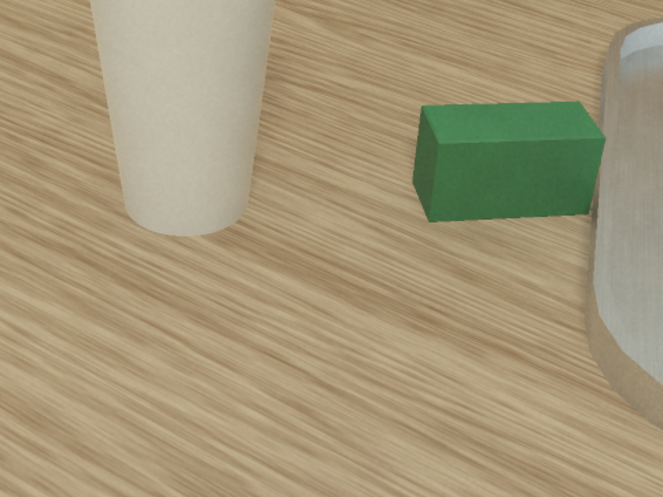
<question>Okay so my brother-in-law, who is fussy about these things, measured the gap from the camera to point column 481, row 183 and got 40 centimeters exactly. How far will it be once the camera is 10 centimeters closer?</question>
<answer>30 centimeters</answer>
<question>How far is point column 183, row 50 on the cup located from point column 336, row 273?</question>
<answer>~9.5 centimeters</answer>
